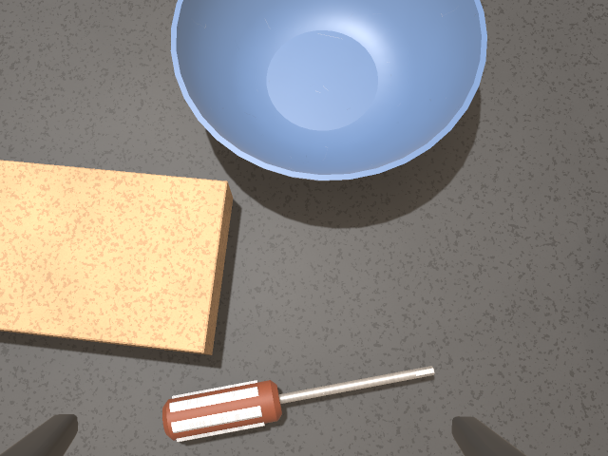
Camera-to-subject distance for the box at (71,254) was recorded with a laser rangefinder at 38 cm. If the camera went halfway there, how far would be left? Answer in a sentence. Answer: That would be 19 cm.
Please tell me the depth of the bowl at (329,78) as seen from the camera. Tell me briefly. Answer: 45.6 cm.
